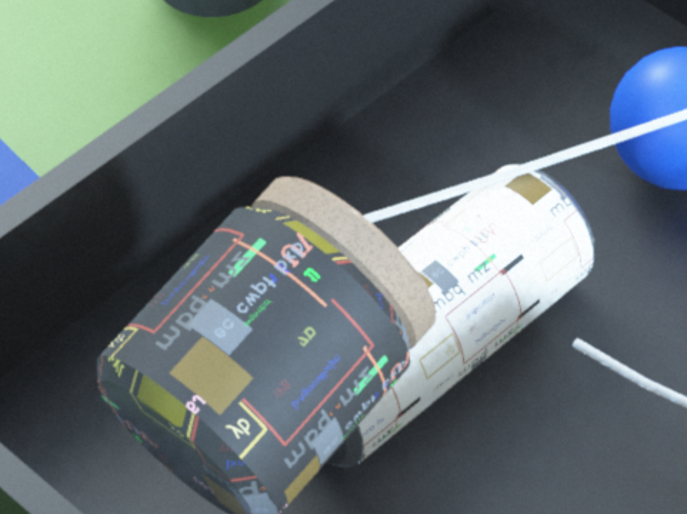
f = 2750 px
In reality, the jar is 8 cm wide.
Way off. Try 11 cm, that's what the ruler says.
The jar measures 11 cm across.
